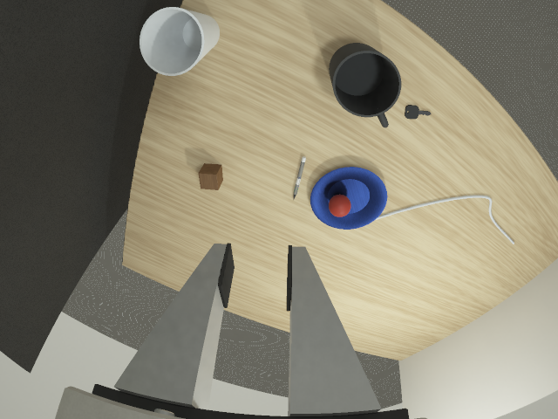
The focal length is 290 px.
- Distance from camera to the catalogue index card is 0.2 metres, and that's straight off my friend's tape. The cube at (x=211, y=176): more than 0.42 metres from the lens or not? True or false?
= true
